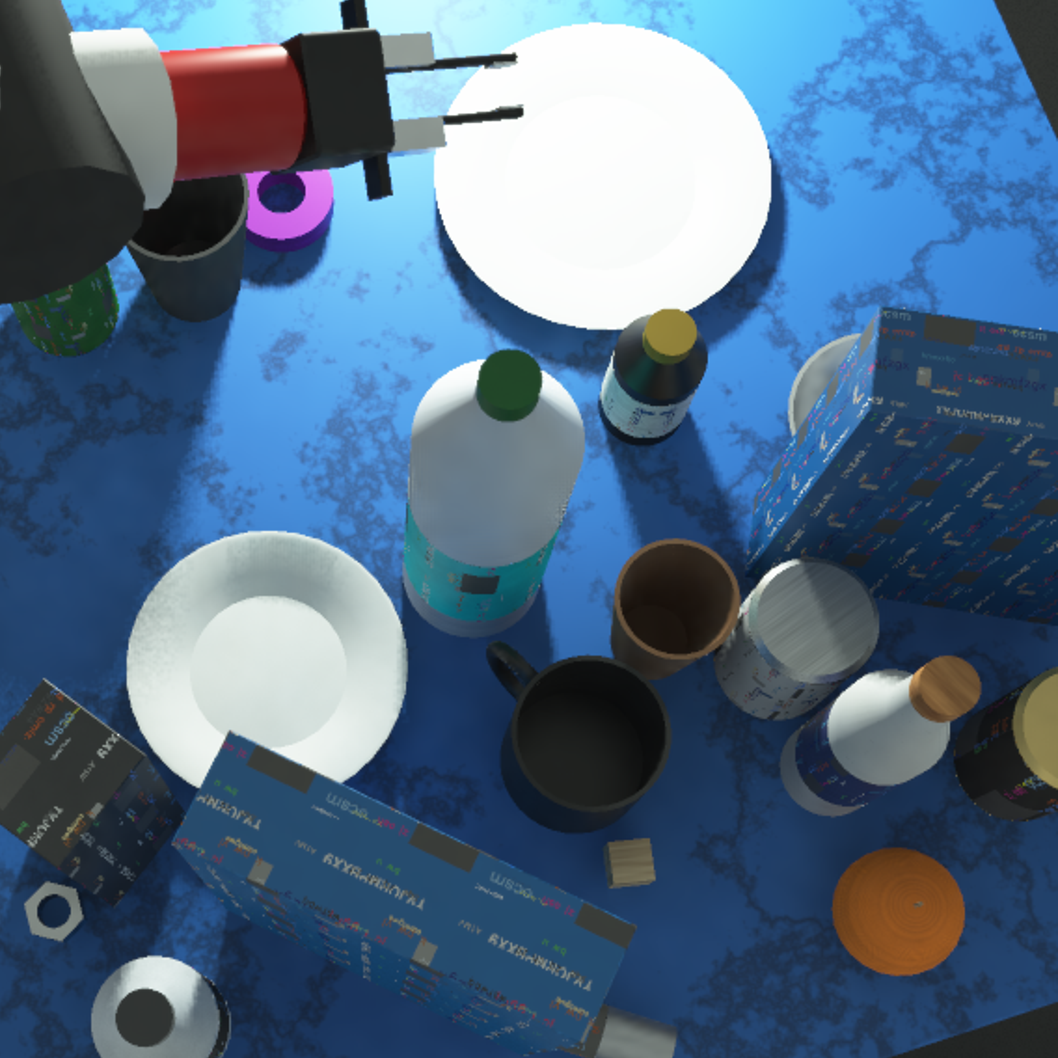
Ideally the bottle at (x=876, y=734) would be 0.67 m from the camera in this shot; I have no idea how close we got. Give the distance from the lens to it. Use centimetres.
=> 91.7 cm
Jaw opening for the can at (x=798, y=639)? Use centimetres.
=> 6.9 cm
